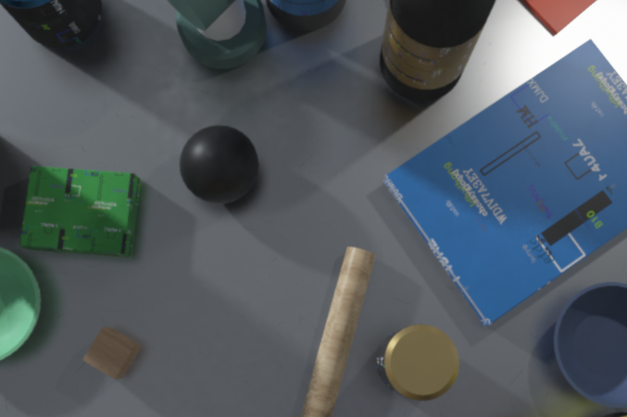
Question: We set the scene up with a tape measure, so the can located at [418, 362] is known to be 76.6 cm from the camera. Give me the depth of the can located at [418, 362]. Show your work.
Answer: Distance from the camera ~ 76.6 cm (as stated)
There's nothing to calculate: the depth is 76.6 cm.
